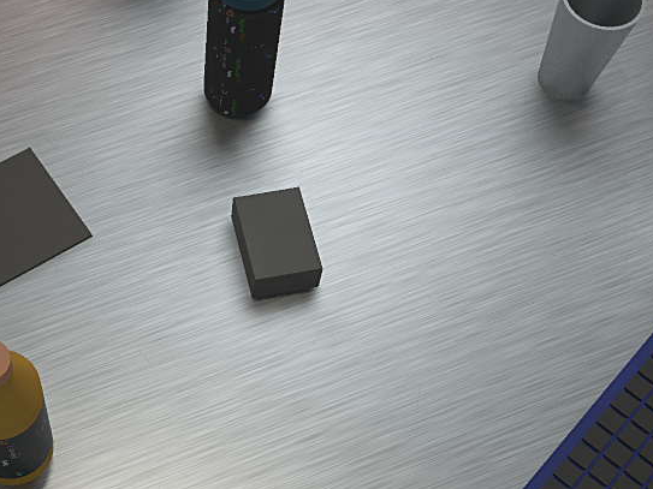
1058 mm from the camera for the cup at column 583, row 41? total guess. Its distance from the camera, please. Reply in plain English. Seen from the camera, the cup at column 583, row 41 lies at a depth of 1038 mm.
